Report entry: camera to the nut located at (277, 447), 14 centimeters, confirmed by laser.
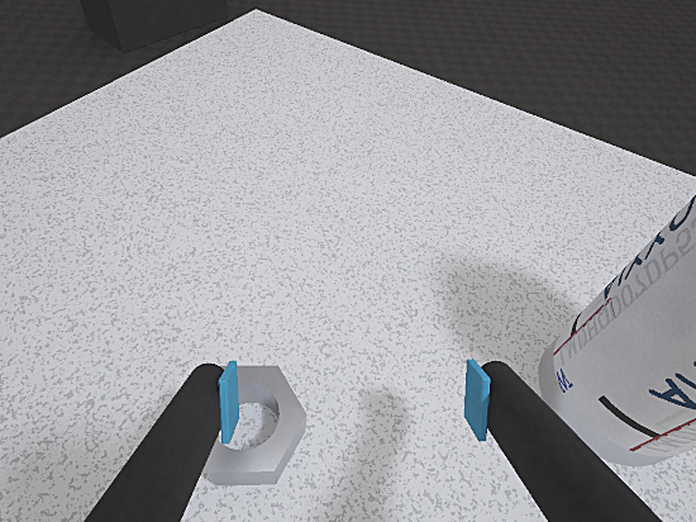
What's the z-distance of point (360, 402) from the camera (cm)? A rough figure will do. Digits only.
17
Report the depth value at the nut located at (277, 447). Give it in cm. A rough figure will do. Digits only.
14
